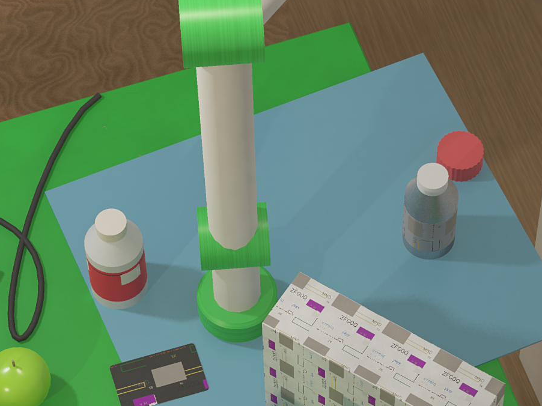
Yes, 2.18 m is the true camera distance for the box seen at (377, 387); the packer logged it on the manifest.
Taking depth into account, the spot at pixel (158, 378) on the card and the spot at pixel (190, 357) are 0.04 m apart.
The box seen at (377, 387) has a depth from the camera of 2.18 m.
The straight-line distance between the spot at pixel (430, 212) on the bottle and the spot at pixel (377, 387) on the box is 0.25 m.
